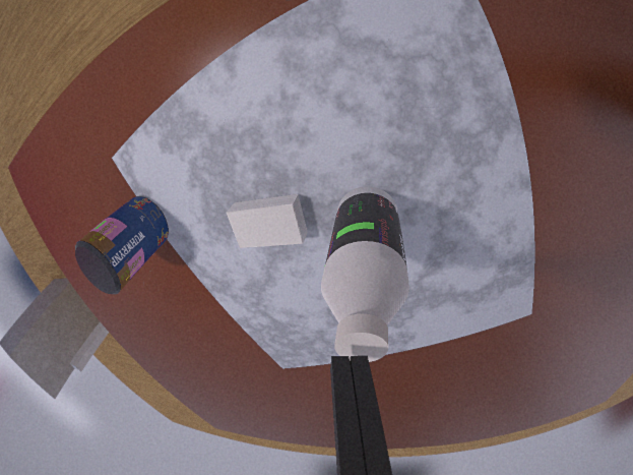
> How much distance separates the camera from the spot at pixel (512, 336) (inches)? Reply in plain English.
Roughly 13.2 inches.
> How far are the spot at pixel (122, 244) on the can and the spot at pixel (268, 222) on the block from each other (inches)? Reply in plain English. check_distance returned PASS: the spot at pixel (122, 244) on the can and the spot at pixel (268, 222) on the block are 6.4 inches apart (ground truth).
That's given as 6.4 inches.
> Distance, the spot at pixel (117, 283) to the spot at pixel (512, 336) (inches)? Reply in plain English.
It comes to 21 inches.
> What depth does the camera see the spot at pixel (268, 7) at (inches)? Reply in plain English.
Depth: 6.9 inches.
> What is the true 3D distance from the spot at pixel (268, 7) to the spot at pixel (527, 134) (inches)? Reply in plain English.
Straight line: 10.1 inches.
